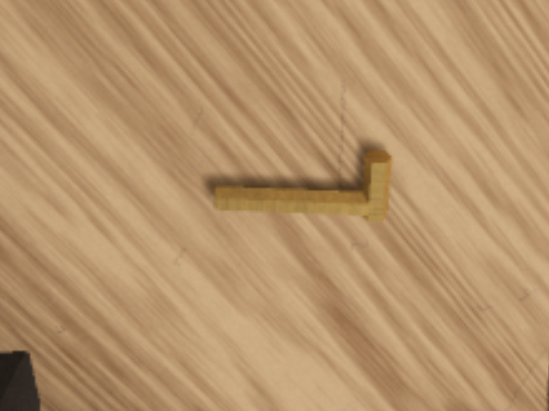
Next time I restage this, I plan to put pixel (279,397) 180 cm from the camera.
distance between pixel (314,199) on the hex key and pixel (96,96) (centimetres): 5
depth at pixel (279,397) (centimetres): 28
